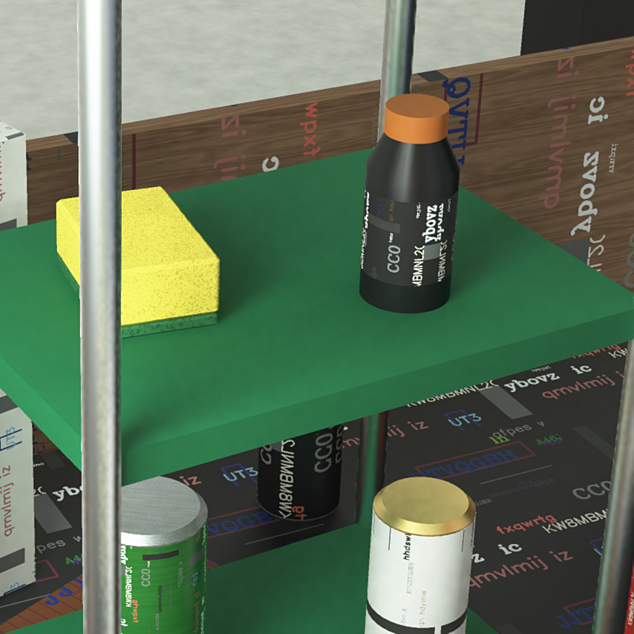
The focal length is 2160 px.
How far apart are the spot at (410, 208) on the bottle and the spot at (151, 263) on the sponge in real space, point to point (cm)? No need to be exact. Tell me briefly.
That's roughly 12 centimeters.
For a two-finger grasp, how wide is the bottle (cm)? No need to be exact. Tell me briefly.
Around 4 centimeters, I'd say.
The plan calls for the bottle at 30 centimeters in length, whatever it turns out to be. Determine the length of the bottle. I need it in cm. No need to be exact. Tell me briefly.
Maybe 11 centimeters.
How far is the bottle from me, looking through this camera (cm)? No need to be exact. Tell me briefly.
Somewhere near 102 centimeters.
